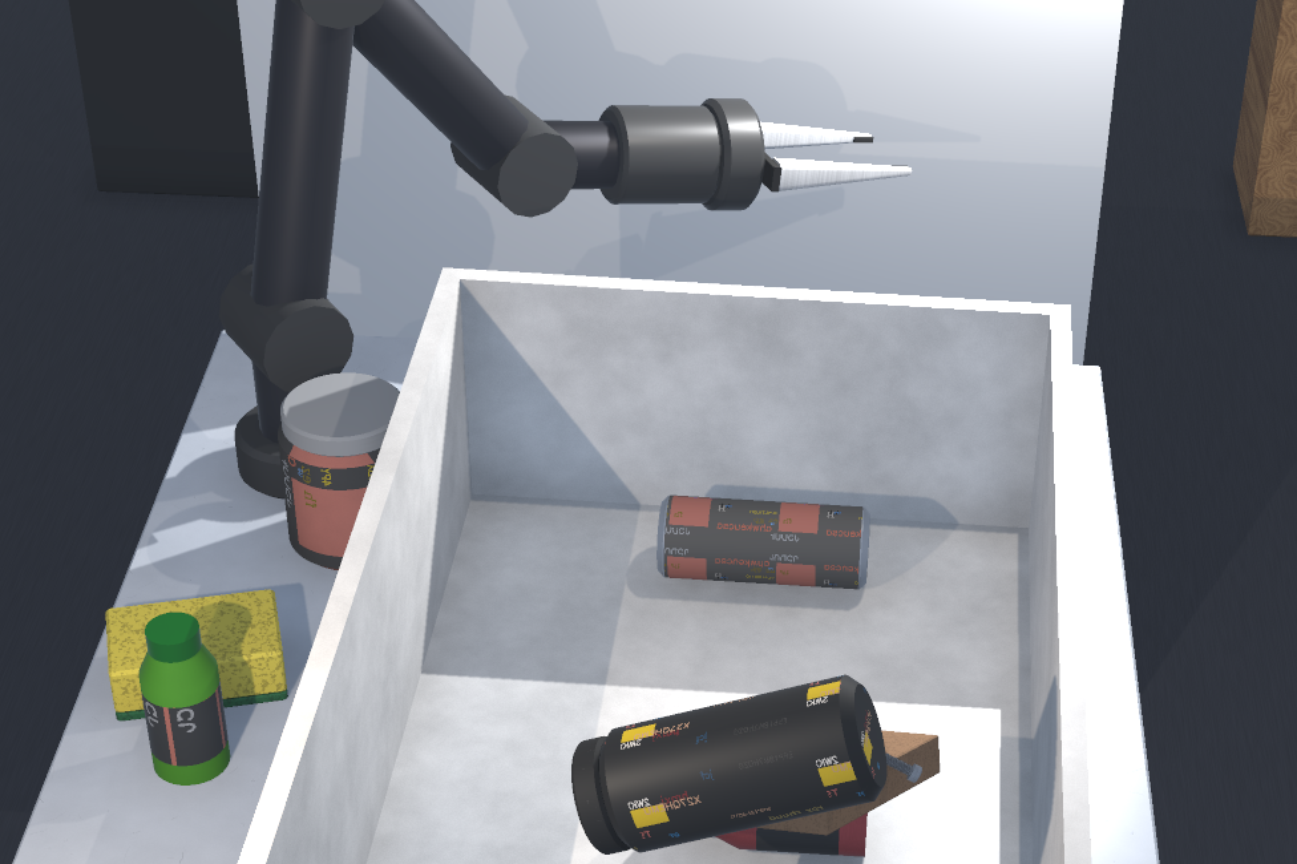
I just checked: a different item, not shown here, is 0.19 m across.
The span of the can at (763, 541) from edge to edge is 0.05 m.
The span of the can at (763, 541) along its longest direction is 0.13 m.
